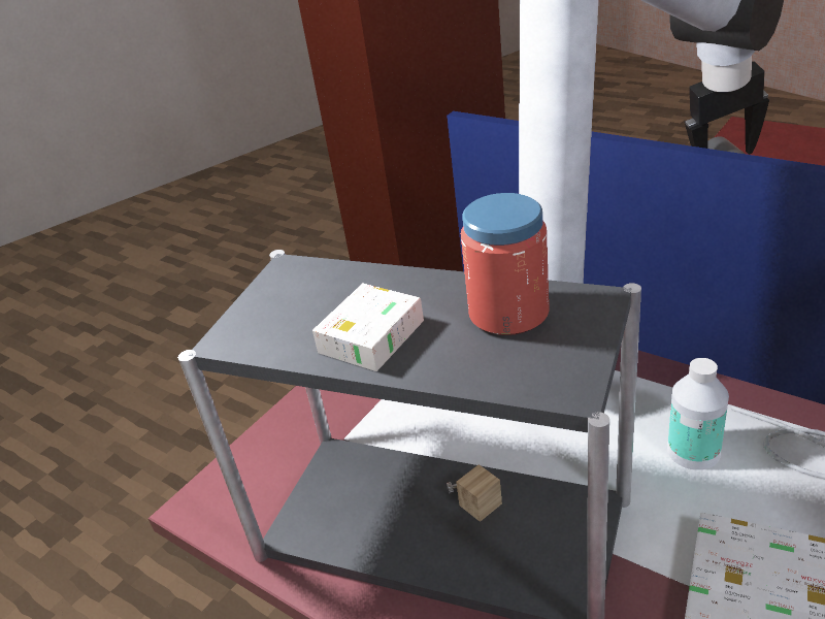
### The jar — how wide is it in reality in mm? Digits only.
72

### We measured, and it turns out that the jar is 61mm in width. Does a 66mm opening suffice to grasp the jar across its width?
Yes

